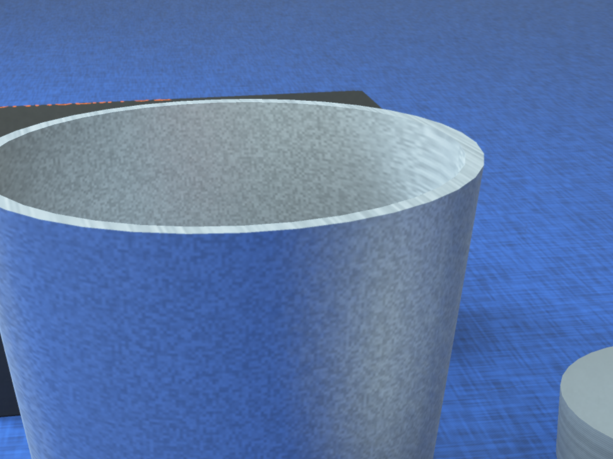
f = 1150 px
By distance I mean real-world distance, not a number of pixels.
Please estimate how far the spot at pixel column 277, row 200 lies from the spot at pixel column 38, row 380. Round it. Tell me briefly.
3 inches

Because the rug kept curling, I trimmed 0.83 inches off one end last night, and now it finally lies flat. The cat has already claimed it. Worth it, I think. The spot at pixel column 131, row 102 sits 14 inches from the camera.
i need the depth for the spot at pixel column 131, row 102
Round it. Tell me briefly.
14 inches, going by the figure you gave.

